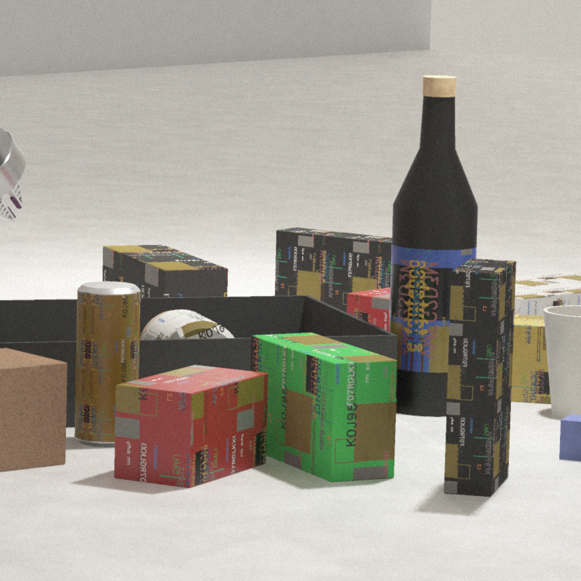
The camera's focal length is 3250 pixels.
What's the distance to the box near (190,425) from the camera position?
The depth is 2.55 metres.
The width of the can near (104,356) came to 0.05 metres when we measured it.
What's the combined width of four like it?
It works out to 0.2 metres.
